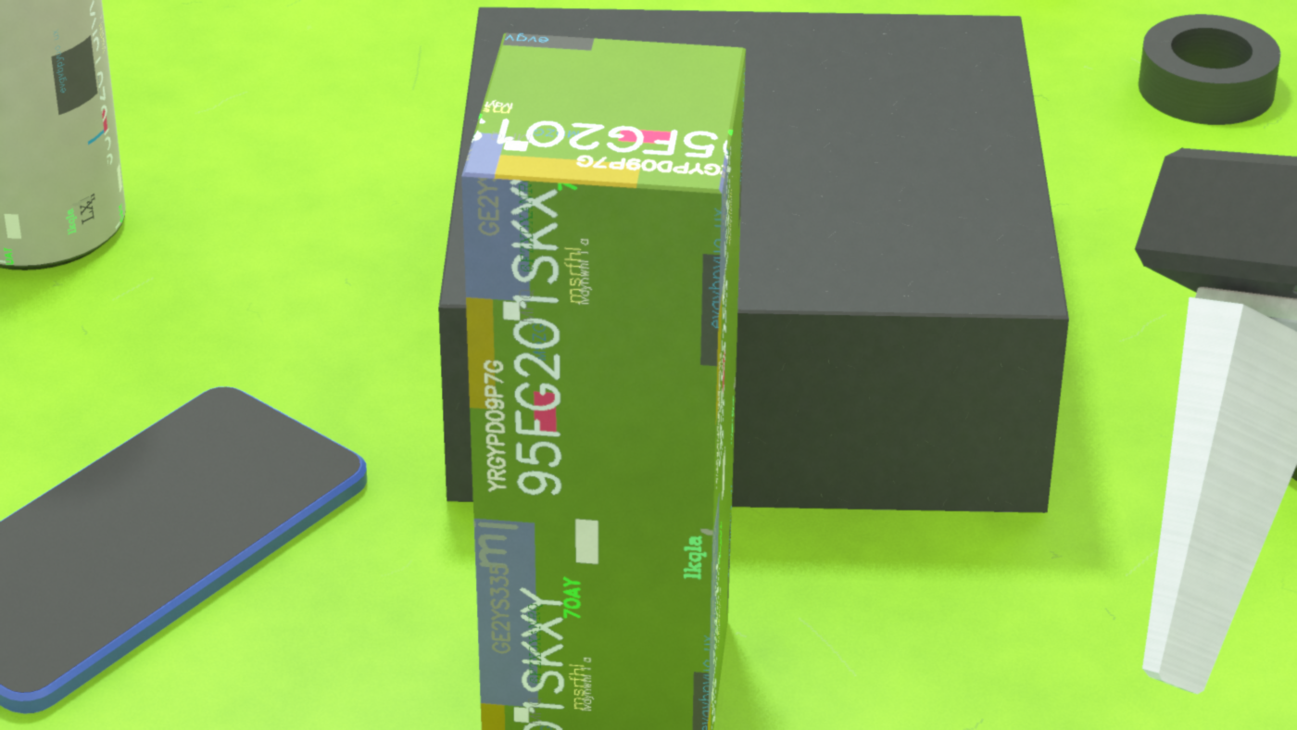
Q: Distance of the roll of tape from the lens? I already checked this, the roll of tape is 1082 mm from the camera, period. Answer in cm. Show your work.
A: Distance from the camera = 108.2 cm (given)
No estimate is needed, so the answer is 108.2 cm.
